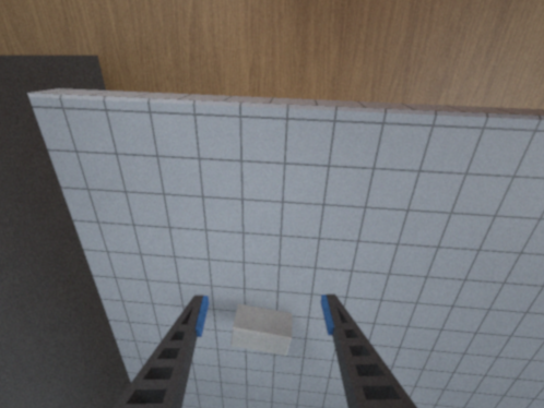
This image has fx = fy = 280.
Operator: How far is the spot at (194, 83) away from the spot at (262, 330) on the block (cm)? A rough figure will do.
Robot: 70 cm
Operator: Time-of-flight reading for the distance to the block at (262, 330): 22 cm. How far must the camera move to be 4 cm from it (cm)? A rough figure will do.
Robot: 18 cm
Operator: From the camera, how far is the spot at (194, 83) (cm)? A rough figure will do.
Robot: 73 cm
